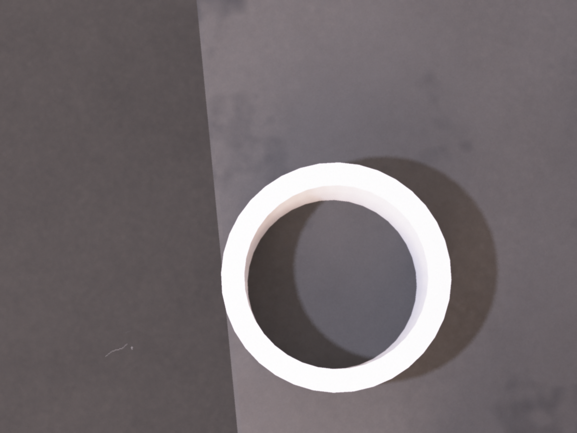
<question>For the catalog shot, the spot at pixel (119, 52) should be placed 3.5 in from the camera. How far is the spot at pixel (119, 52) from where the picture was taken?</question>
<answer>48.1 in.</answer>
